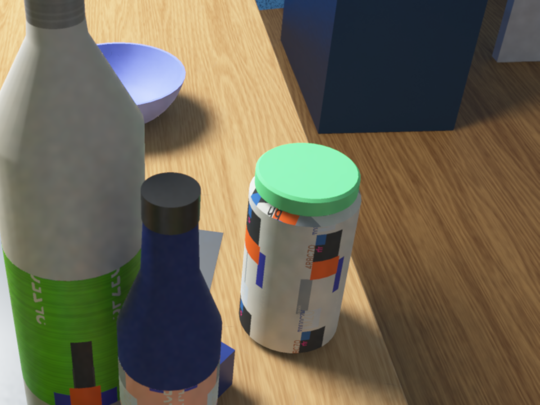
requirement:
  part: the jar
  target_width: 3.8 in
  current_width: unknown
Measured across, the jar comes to 3 in.
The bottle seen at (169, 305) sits 16 in from the camera.
